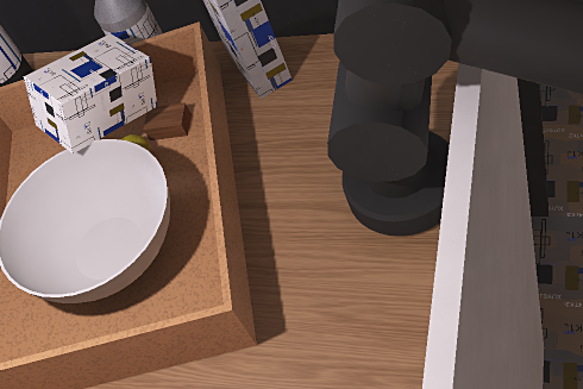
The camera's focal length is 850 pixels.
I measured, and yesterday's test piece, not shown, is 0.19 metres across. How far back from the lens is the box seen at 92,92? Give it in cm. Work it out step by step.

True size ≈ 9.8 cm
Edge pixels: (74, 53), (113, 130)
Size in the image = √((113 - 74)² + (130 - 53)²) = 86 px
Distance from the camera = focal length × true size / size in the image = 850 × 9.8 / 86 = 96.9 cm
